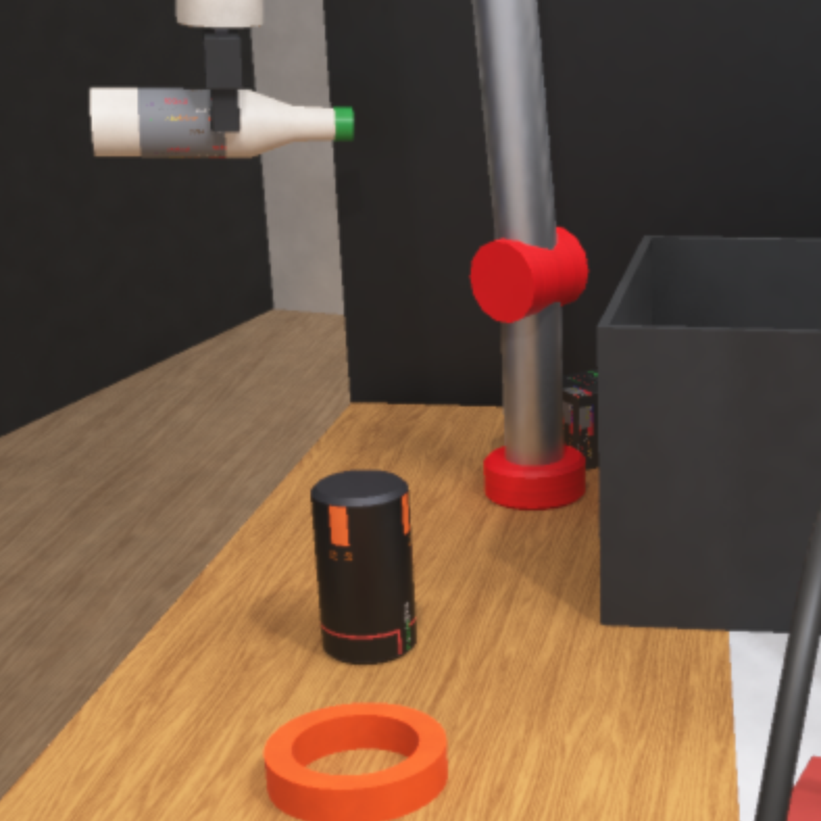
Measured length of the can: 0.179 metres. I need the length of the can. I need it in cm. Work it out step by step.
Physical span: about 17.9 cm (from the question)
There's nothing to calculate: the length is 17.9 cm.
